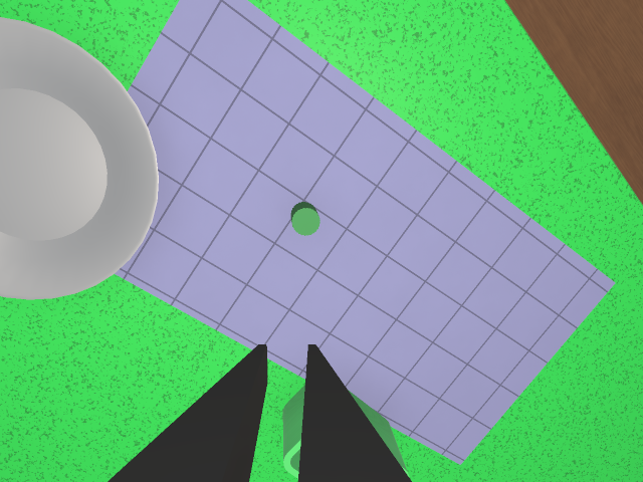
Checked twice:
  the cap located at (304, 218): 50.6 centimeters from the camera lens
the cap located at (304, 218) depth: 50.6 centimeters.
